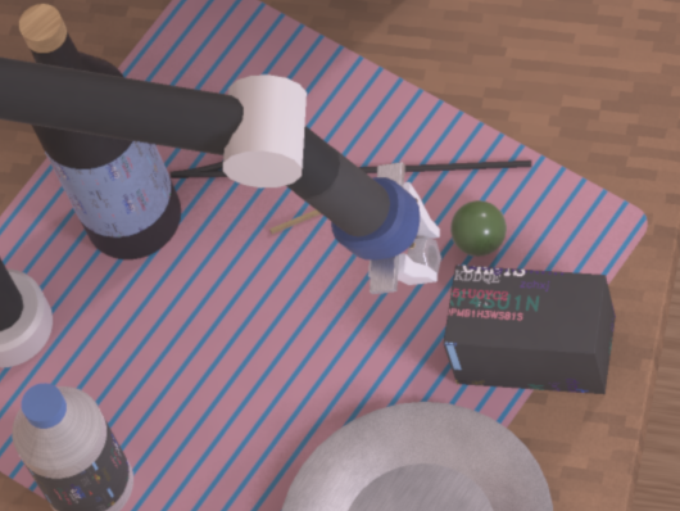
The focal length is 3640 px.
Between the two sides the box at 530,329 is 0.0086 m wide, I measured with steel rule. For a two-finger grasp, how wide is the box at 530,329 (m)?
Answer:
That 0.0086 m doesn't fit this picture. I'd estimate 0.12 m.
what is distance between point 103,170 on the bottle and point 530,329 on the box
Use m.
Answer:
about 0.34 m
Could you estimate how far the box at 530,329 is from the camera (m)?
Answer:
about 2.66 m
